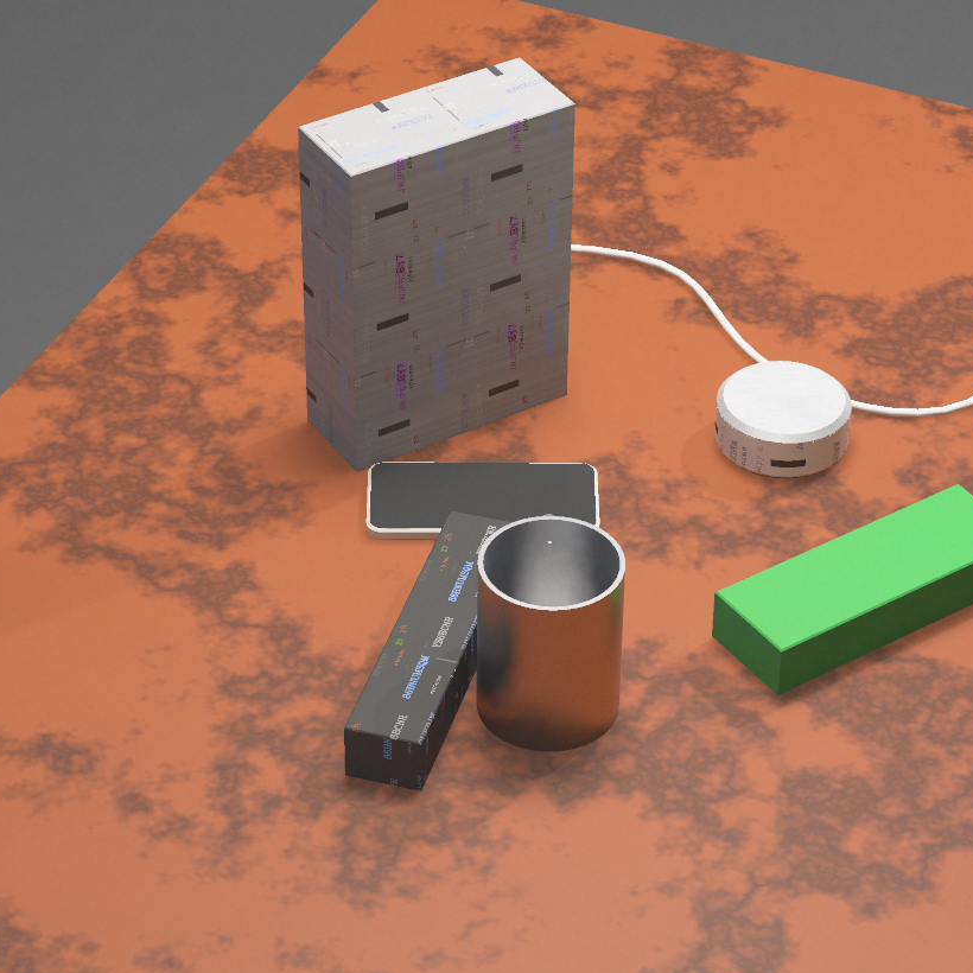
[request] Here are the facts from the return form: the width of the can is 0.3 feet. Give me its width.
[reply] 0.3 feet
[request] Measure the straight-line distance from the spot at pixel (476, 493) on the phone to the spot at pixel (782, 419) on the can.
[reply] 0.7 feet
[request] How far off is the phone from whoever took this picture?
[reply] The depth is 7.4 feet.
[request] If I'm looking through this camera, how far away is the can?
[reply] 7.4 feet.
